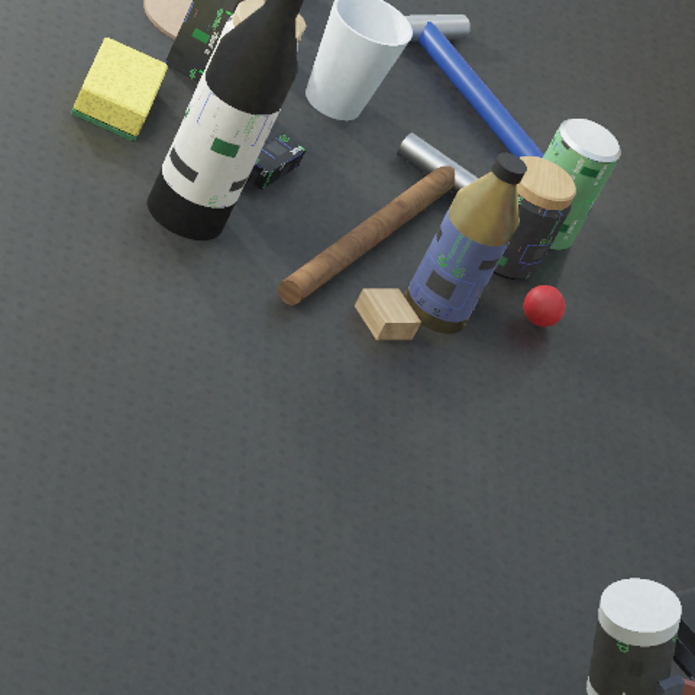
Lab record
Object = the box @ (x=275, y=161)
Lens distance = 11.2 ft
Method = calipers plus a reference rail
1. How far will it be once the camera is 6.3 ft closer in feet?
4.9 ft.
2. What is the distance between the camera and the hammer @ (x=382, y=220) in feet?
About 11.2 ft.
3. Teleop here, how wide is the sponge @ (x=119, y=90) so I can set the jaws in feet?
About 0.2 ft.
